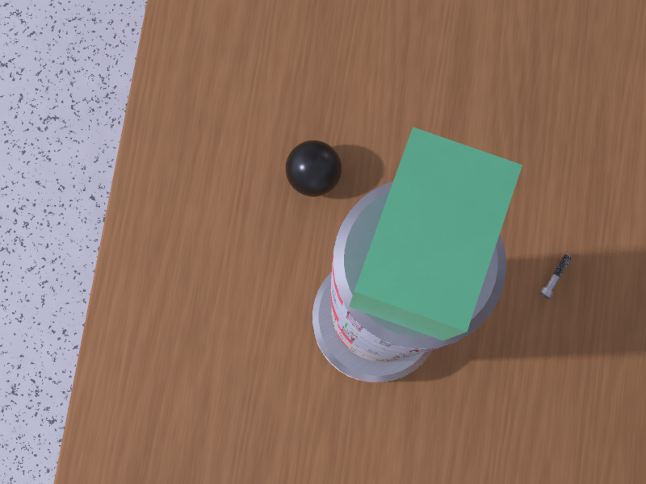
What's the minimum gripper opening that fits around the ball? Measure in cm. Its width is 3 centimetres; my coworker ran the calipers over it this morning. 3 centimetres.
